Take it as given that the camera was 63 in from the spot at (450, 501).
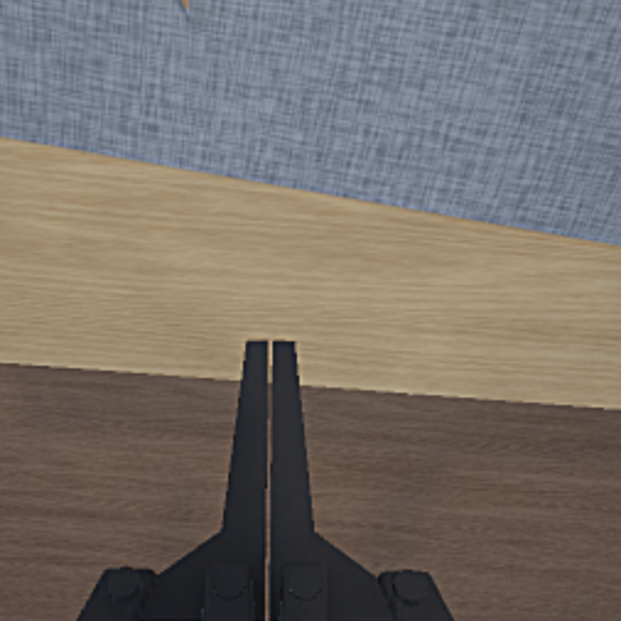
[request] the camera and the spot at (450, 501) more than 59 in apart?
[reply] Yes.
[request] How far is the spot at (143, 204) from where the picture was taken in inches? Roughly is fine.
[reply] Depth: 15 in.
